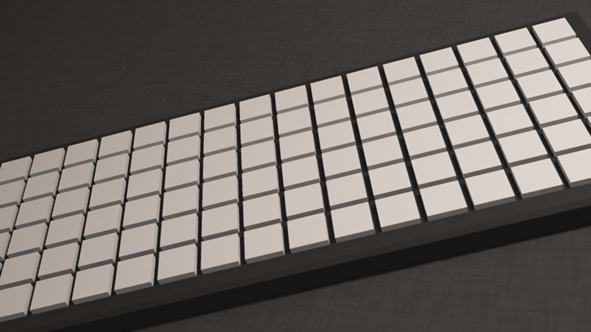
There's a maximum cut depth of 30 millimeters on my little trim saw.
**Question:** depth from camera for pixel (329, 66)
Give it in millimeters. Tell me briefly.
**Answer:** I'd say 438 millimeters.

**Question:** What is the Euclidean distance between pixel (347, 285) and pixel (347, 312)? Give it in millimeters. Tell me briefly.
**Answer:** The distance is about 13 millimeters.

